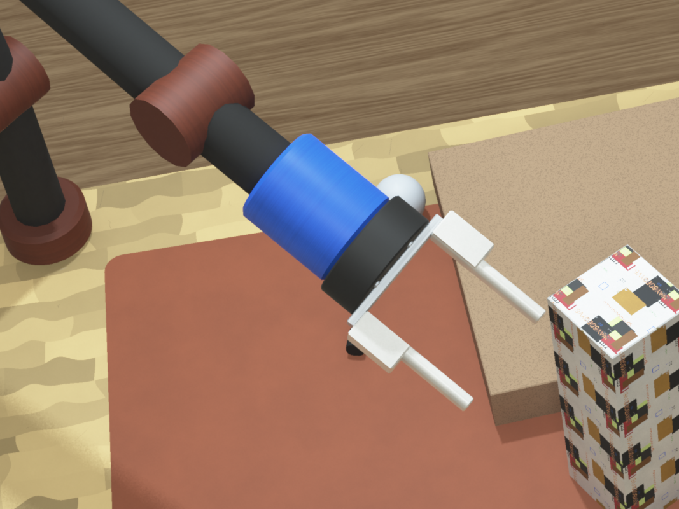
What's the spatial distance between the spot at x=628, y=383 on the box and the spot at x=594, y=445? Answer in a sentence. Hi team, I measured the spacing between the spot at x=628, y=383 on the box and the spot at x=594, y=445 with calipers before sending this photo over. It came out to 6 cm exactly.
I'll go with the given 6 cm.
